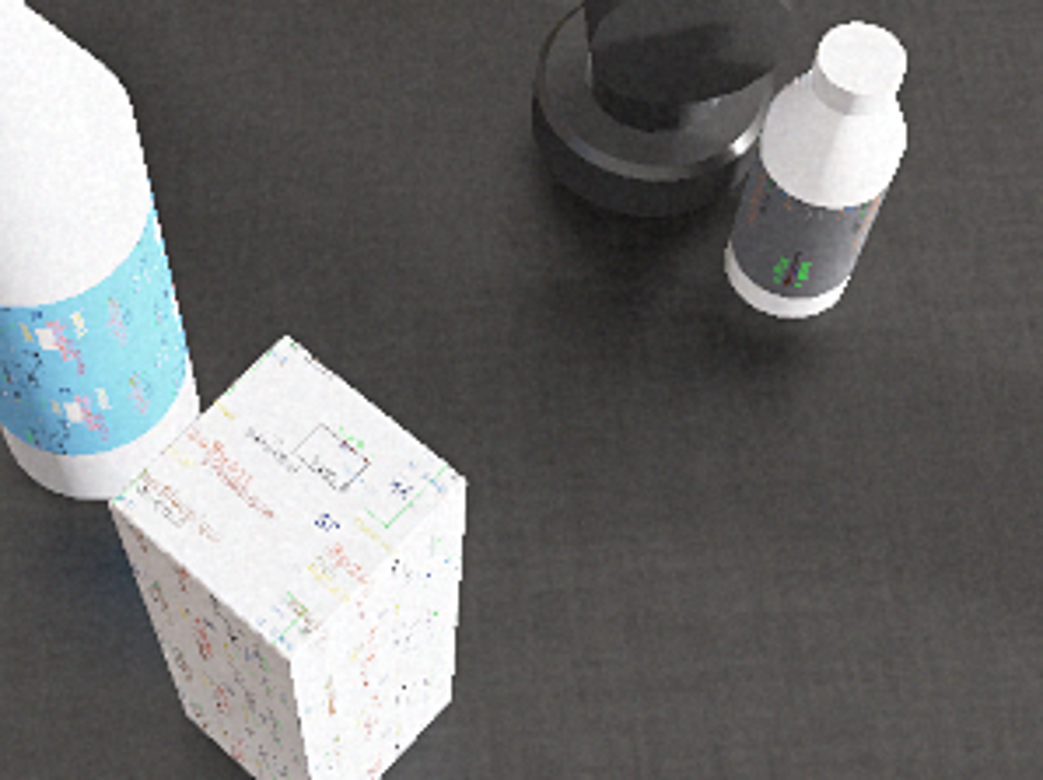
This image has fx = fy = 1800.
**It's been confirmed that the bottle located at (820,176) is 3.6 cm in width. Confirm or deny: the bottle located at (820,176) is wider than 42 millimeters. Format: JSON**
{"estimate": false}

